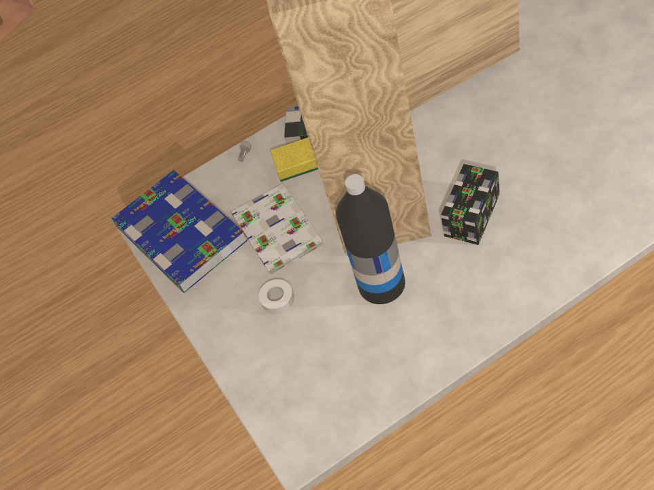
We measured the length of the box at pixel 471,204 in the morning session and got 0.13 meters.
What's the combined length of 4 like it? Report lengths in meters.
0.52 meters

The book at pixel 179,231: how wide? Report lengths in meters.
0.15 meters

